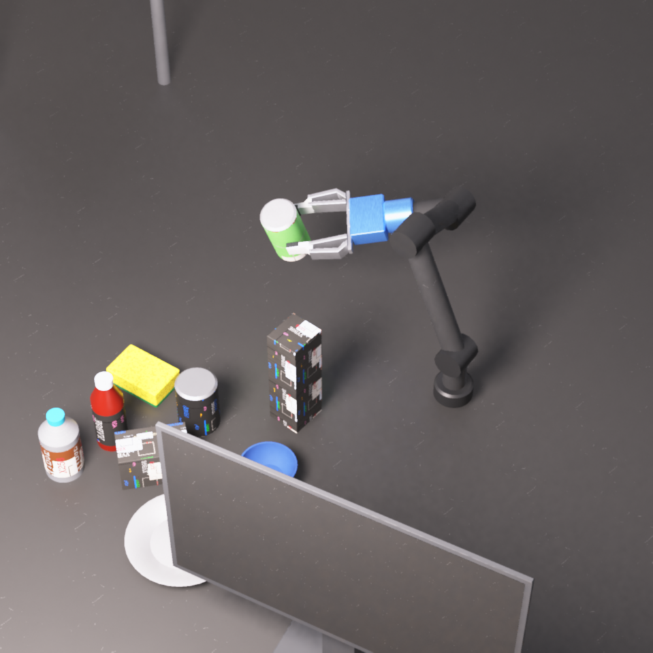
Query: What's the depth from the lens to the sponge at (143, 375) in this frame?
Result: Estimated at 2.95 m.
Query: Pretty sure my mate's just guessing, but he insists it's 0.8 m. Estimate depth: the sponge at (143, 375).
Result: 2.95 m.
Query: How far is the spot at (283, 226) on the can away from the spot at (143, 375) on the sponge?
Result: My estimate is 0.37 m.
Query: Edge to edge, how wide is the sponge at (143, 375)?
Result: Probably around 0.08 m.
